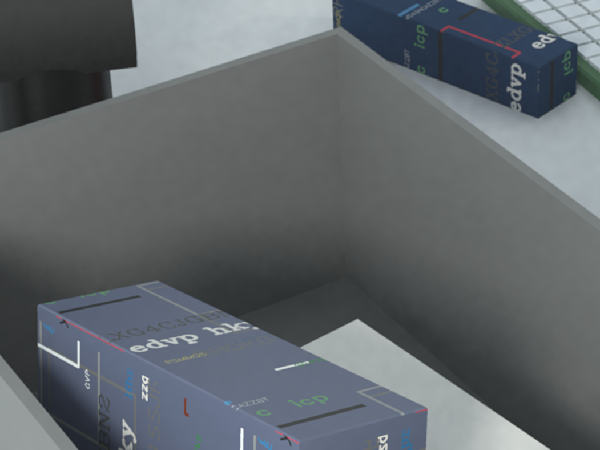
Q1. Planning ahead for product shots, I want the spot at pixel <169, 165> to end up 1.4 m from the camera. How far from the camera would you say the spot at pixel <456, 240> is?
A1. 1.212 m.

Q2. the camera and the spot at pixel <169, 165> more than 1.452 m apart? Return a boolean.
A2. False

